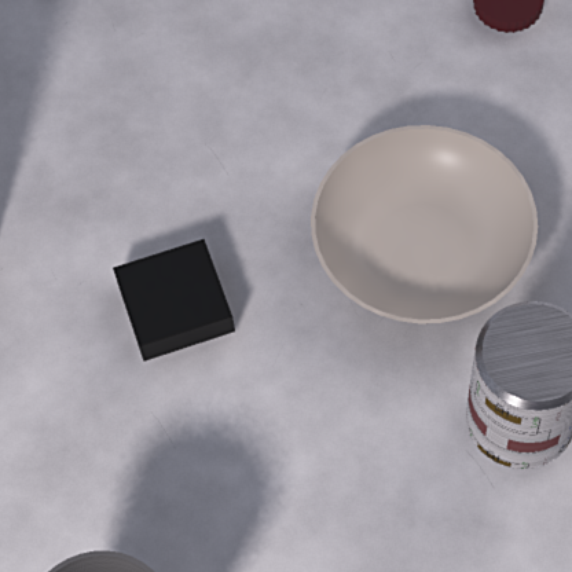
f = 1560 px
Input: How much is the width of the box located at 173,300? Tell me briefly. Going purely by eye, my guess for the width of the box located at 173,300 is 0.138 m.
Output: Just about 0.067 m.
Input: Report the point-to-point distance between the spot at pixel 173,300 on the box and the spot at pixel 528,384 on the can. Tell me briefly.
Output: Looks like 0.265 m.
